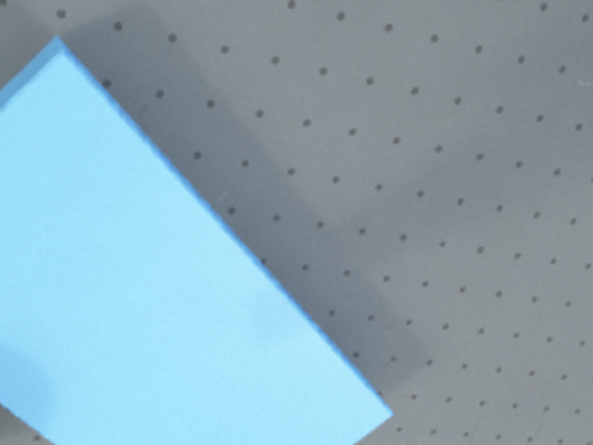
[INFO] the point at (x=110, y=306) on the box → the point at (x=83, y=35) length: 7.1 cm
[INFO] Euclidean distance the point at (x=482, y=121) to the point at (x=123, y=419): 14 cm
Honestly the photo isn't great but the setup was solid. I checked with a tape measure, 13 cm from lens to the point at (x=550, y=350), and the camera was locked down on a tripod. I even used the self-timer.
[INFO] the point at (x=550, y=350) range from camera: 13 cm
